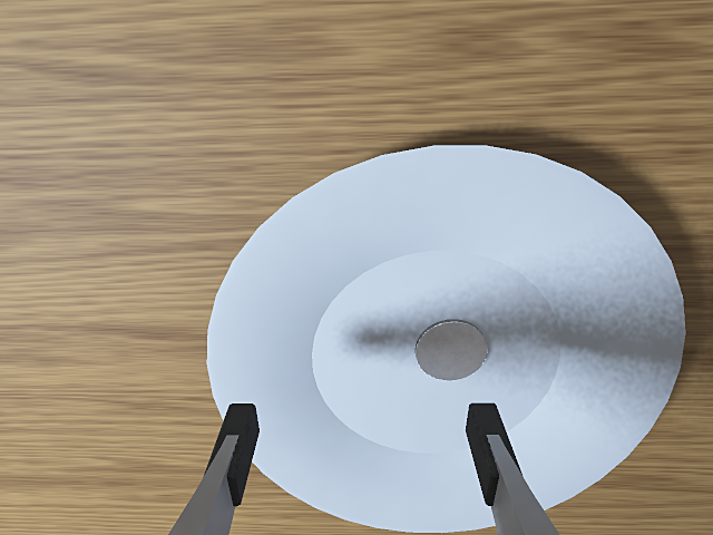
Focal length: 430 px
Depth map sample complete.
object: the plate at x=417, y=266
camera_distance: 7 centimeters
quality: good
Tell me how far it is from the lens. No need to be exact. 7 centimeters
